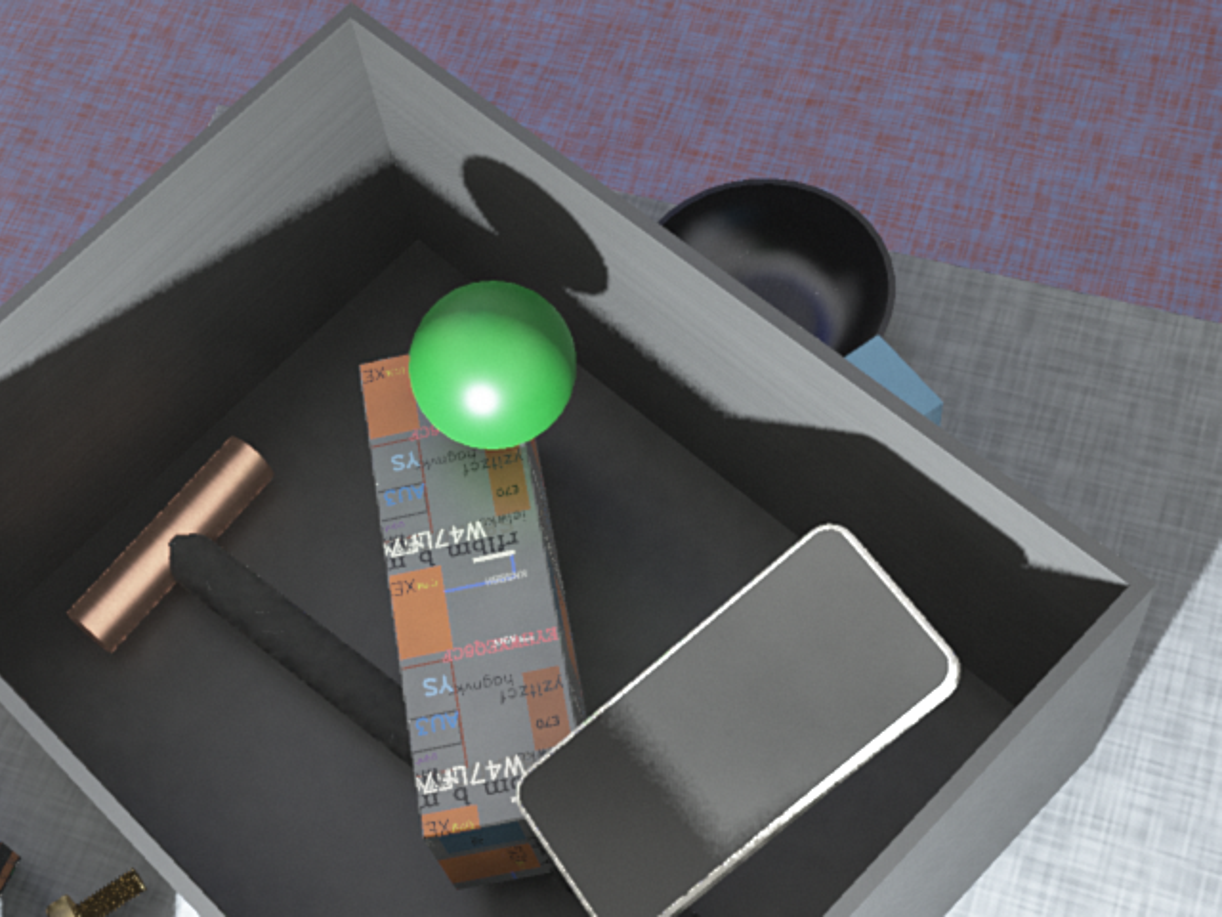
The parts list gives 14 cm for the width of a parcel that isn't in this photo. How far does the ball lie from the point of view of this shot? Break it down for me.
True span ≈ 6.4 cm
Edges: (434, 422), (550, 306)
Span in pixels = √((550 - 434)² + (422 - 306)²) = 164 px
Focal length ≈ 2010 px
Distance = focal length · true span / span in pixels = 2010 · 6.4 / 164 = 78.4 cm
